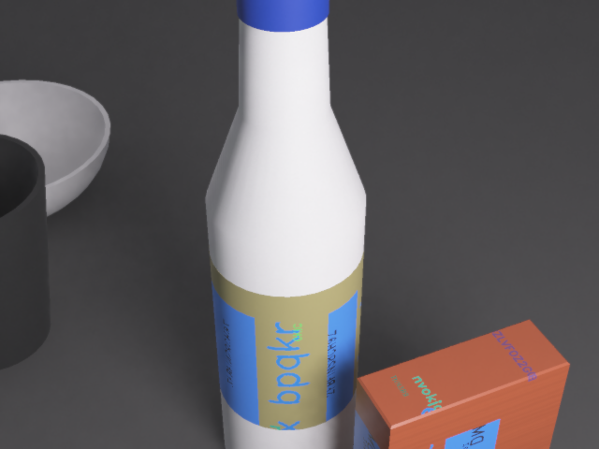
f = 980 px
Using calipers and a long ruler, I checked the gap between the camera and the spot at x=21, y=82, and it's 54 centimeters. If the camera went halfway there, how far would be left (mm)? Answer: 270 mm
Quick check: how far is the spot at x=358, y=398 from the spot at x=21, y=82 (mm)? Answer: 313 mm
